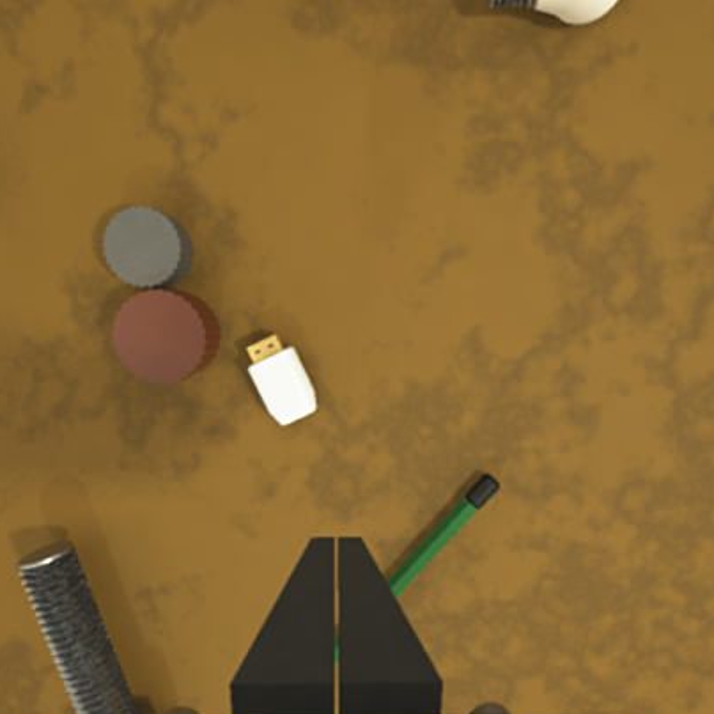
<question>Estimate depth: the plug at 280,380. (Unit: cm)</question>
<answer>about 18.5 centimeters</answer>
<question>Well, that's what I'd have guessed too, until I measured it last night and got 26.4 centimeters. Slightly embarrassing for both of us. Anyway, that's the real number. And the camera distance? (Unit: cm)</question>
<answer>26.4 centimeters</answer>
